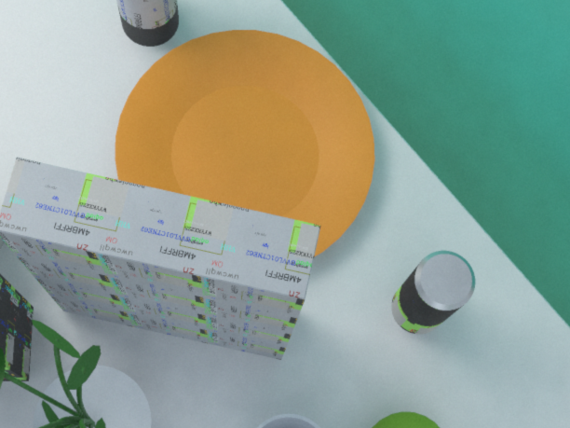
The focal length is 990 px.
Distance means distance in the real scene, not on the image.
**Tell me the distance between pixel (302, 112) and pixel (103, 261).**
387 mm

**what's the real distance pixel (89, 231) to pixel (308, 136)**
388 mm

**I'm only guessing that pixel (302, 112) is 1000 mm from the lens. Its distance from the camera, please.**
1026 mm

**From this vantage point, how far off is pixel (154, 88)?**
1011 mm

